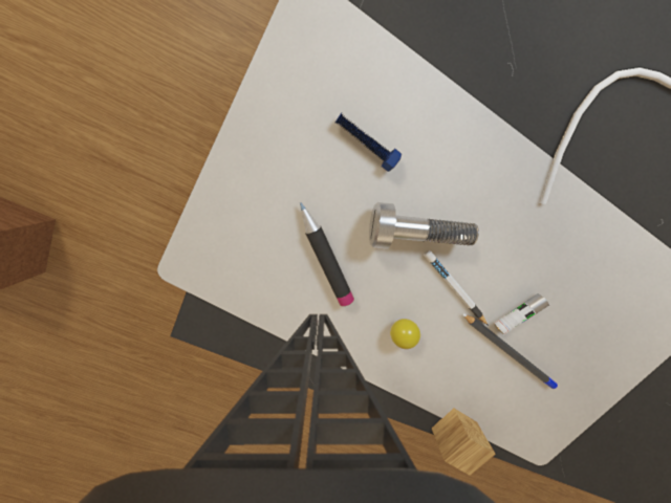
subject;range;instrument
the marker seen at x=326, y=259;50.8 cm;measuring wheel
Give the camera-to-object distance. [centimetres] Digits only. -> 50.8
